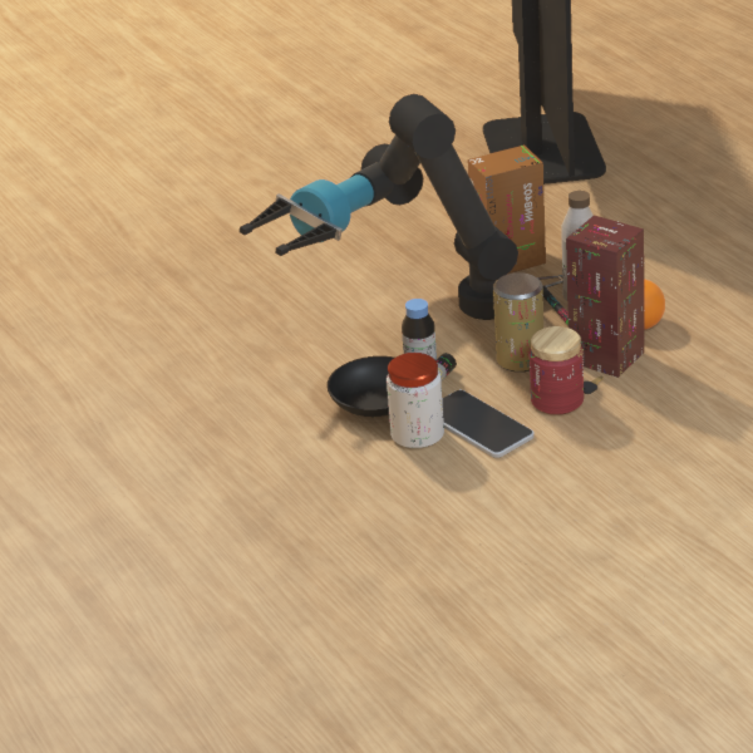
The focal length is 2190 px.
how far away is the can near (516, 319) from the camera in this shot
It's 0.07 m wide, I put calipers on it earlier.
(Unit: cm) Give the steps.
Real span = 7.0 cm (as stated)
Edge pixels: (495, 322), (542, 322)
Apparent span = 542 - 495 = 47 px
Distance = focal length * real span / apparent span = 2190 * 7.0 / 47 = 326.2 cm
